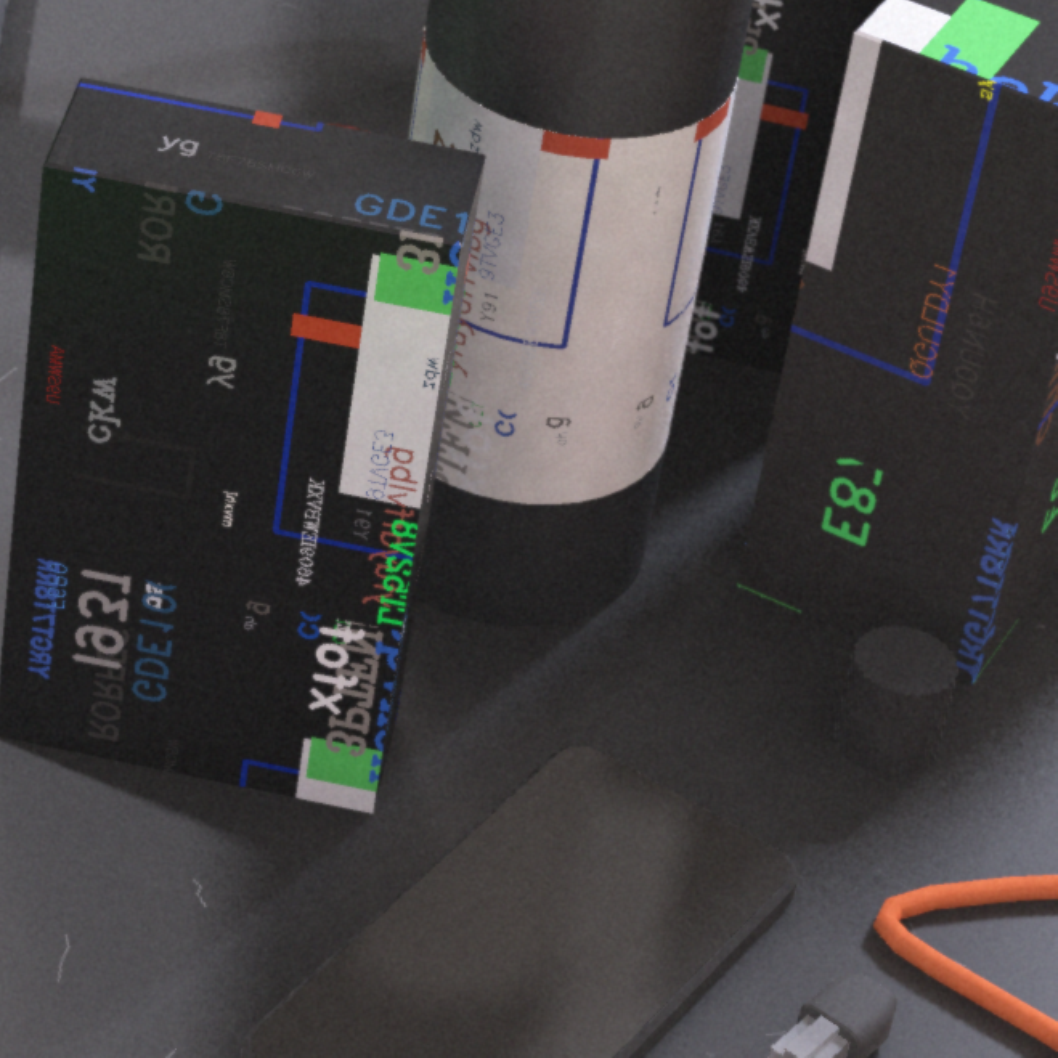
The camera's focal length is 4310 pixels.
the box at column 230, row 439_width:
9.5 cm
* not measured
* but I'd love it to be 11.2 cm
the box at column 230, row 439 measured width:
9.5 cm
